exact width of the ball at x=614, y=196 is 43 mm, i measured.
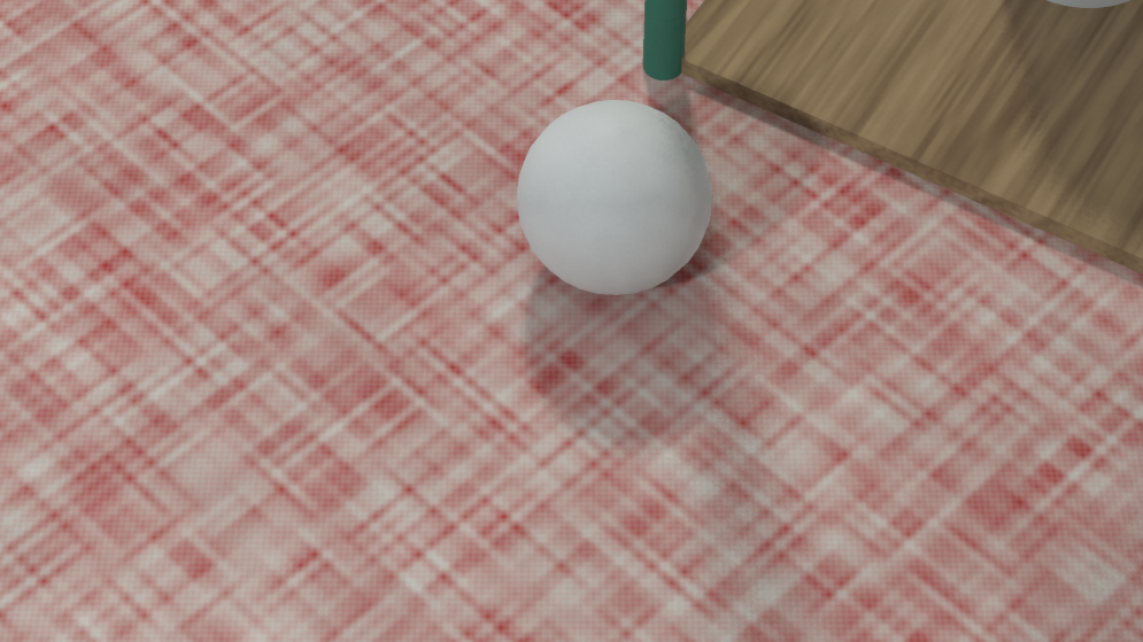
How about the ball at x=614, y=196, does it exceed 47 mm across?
No.

